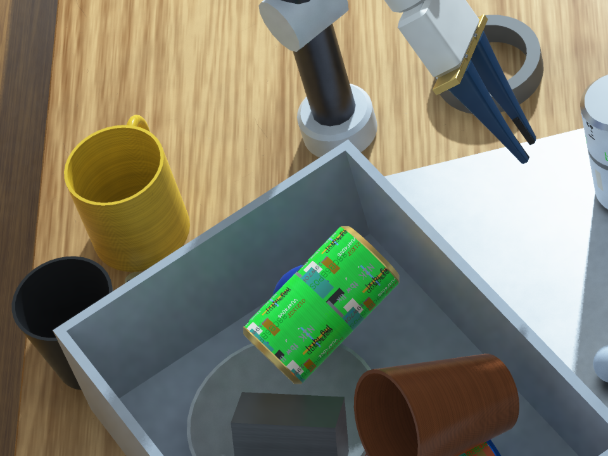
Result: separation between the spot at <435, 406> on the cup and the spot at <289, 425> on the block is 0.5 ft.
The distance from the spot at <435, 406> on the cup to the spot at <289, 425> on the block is 0.5 ft.
